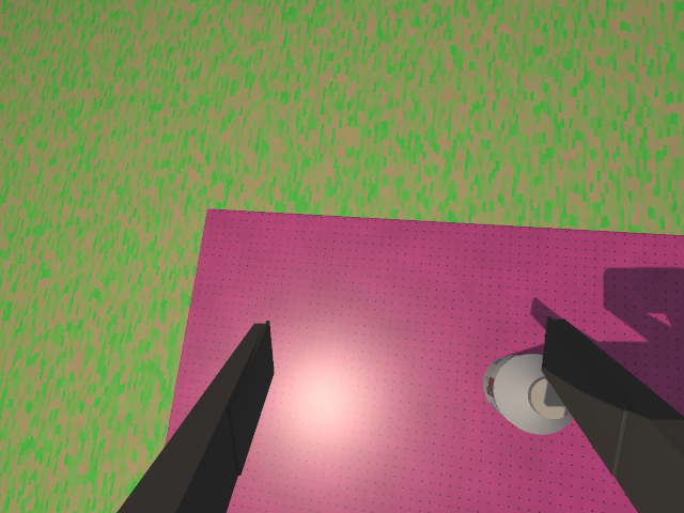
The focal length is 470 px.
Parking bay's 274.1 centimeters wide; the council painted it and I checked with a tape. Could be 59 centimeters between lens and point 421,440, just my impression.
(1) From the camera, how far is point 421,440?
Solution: 53 centimeters
